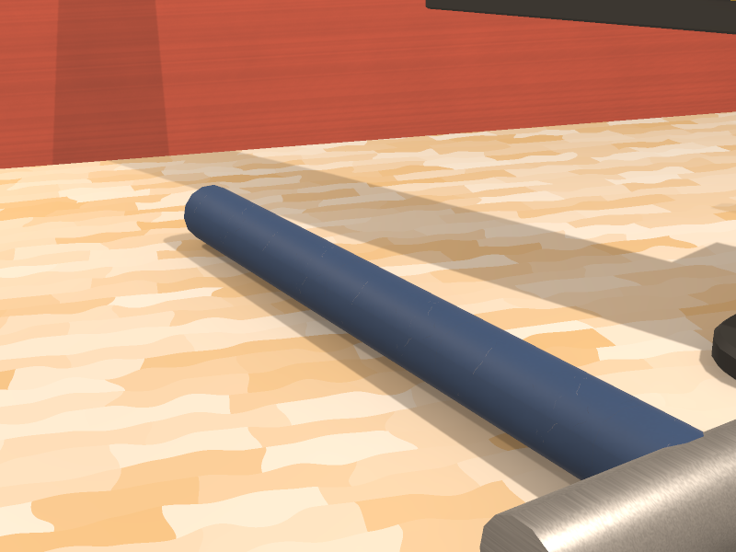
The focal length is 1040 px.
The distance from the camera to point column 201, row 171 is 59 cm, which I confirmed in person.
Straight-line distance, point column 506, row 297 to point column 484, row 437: 11 cm.
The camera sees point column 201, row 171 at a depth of 59 cm.
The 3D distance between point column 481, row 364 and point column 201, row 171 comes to 34 cm.
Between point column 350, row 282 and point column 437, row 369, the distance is 6 cm.
